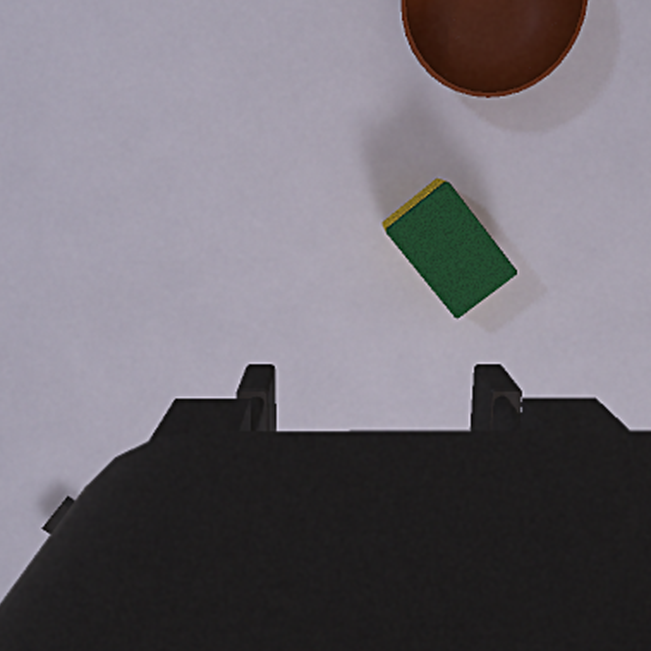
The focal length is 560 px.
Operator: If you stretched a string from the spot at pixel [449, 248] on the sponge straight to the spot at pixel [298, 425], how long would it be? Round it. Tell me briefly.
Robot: Just about 8 inches.
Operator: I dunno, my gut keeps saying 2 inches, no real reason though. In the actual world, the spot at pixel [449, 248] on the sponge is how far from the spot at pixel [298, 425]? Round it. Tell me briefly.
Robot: roughly 8 inches
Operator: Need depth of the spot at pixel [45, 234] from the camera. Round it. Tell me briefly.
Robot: It's 17 inches away.
